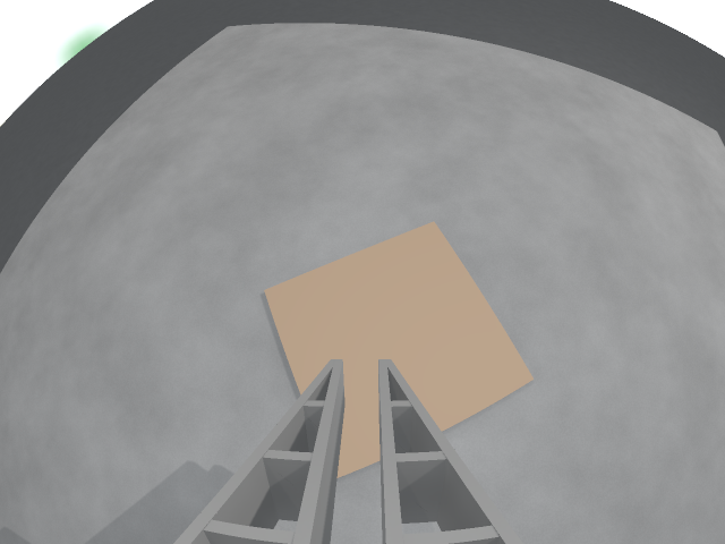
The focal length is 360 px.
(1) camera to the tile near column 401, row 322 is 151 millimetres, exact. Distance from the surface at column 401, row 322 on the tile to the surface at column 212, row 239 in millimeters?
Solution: The segment joining the surface at column 401, row 322 on the tile and the surface at column 212, row 239 has a length of 111 millimetres.
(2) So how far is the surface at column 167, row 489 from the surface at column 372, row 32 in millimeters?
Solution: The Euclidean distance from the surface at column 167, row 489 to the surface at column 372, row 32 measures 392 millimetres.
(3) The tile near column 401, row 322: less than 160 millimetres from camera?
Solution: Yep.
